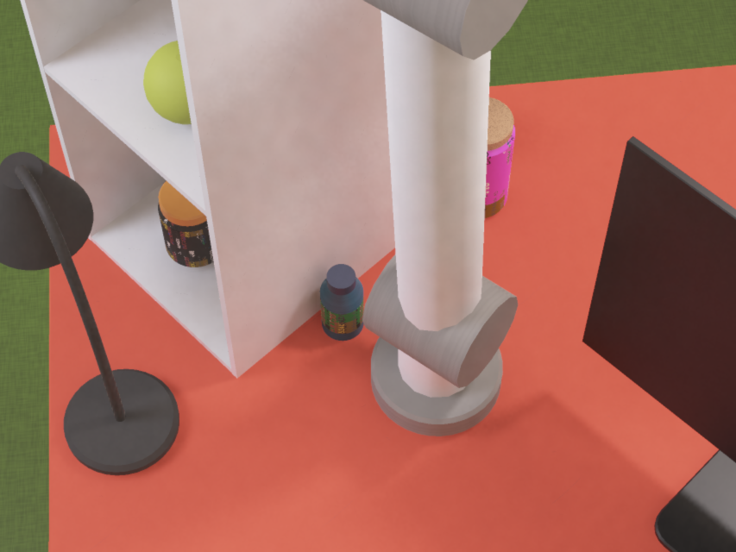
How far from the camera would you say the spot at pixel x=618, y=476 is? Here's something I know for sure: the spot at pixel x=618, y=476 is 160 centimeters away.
160 centimeters
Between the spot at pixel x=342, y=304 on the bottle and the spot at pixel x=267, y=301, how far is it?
8.1 centimeters
